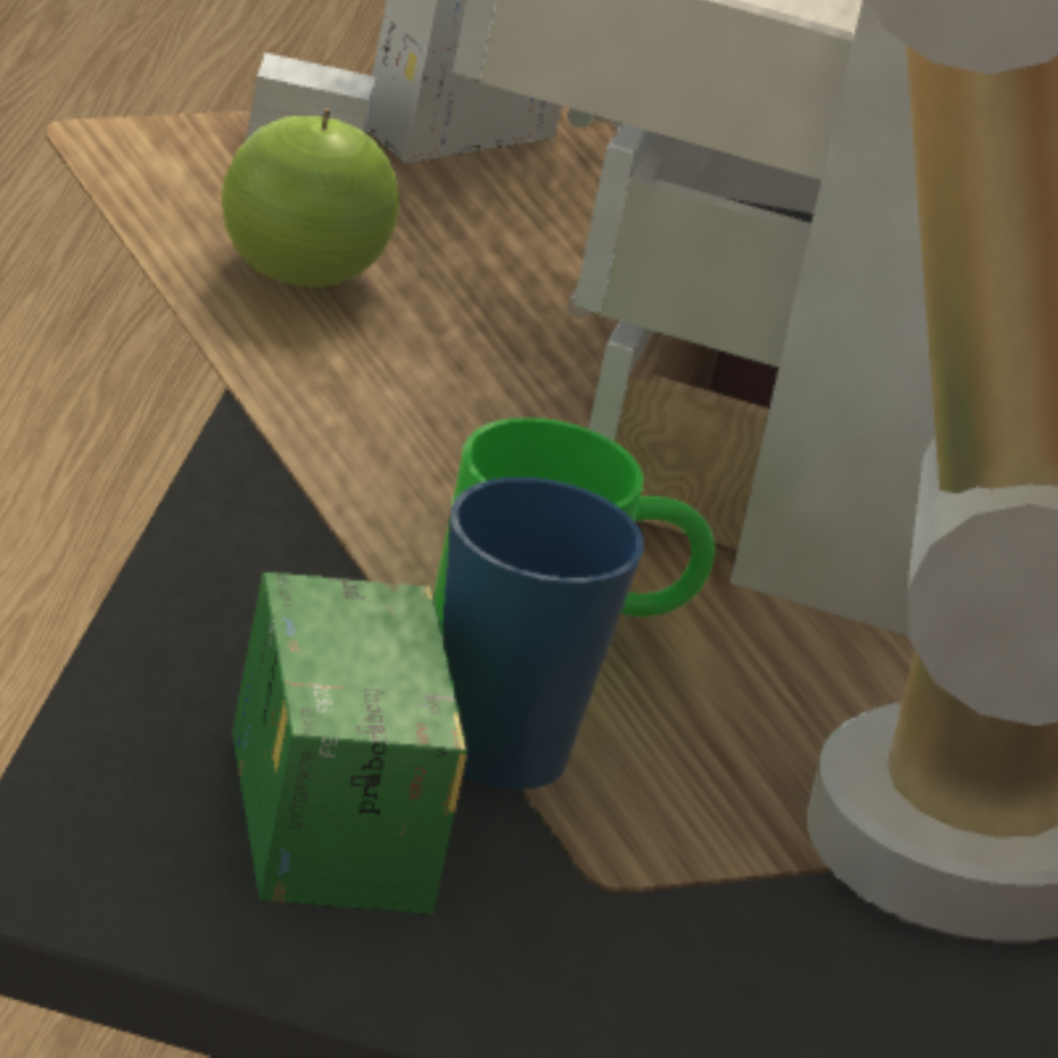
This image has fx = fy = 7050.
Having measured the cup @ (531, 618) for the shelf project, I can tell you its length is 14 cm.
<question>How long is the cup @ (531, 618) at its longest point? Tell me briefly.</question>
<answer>14 cm end to end.</answer>
